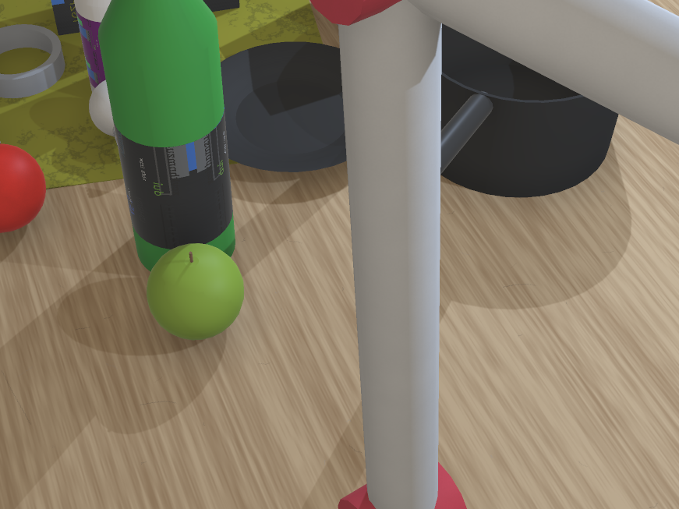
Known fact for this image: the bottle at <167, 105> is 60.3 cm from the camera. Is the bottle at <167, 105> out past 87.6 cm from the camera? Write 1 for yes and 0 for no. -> 0
